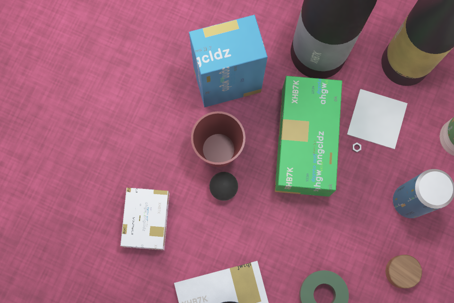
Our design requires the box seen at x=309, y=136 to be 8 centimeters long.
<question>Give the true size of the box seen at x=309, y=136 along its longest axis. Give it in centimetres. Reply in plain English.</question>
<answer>I'd put the box seen at x=309, y=136 at 17 centimeters.</answer>
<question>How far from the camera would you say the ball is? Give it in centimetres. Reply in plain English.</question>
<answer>102 centimeters.</answer>
